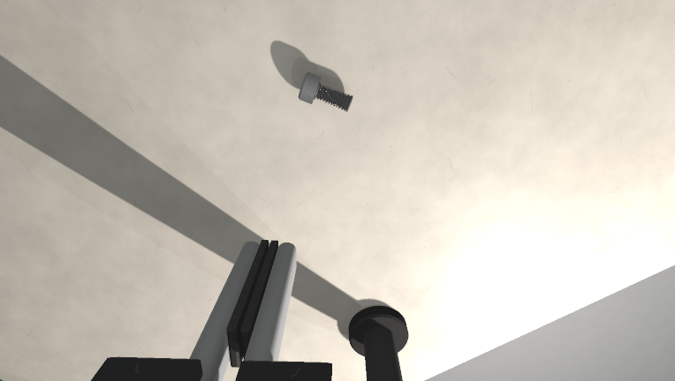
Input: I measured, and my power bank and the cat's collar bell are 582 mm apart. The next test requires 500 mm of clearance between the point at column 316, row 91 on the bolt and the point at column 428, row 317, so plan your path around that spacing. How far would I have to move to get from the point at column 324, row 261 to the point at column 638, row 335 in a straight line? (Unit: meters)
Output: 1.786 m
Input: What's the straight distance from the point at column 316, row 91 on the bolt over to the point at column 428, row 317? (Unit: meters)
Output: 0.375 m
